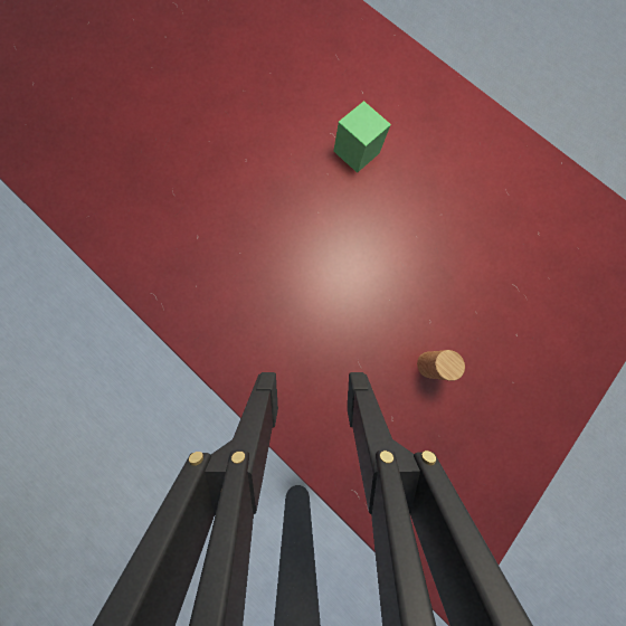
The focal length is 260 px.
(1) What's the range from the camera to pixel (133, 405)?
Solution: around 99 centimeters
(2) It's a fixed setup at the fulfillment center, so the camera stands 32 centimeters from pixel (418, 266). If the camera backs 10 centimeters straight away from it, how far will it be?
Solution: 42 centimeters
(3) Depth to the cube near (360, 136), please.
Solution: around 30 centimeters
